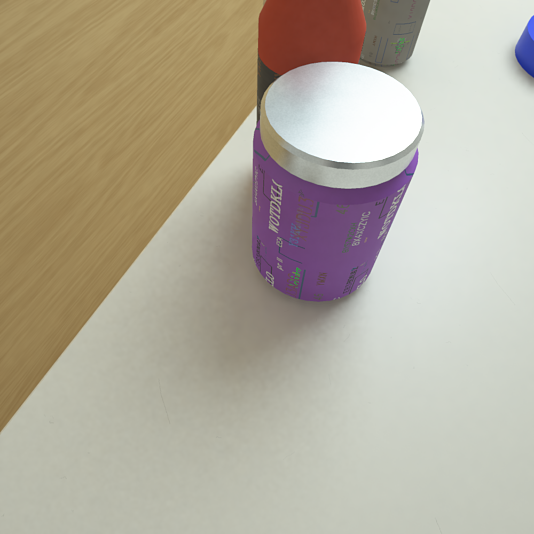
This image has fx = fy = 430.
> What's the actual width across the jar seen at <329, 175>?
73 millimeters
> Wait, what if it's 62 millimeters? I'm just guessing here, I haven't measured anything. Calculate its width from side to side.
73 millimeters
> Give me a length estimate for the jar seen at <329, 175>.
130 millimeters
